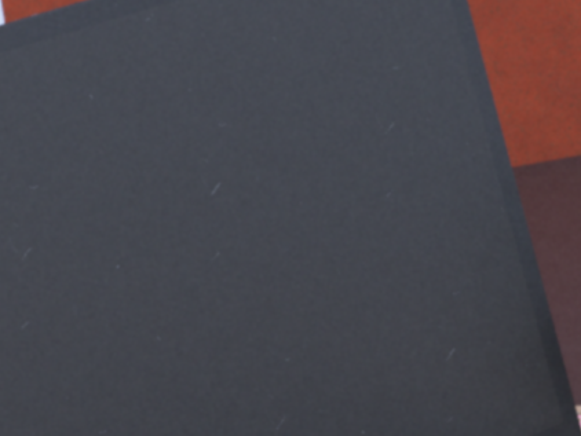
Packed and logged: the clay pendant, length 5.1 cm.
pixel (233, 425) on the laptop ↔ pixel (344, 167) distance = 11 cm
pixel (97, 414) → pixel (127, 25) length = 13.7 cm
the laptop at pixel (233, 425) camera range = 121.9 cm
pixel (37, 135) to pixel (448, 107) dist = 19.1 cm
